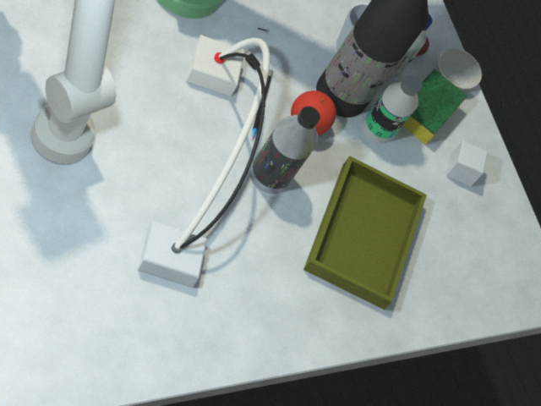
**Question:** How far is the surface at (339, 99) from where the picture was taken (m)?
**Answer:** 2.25 m

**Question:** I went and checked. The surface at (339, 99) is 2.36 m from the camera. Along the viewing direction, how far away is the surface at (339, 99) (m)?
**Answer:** 2.36 m

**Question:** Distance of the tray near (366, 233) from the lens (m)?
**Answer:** 2.29 m

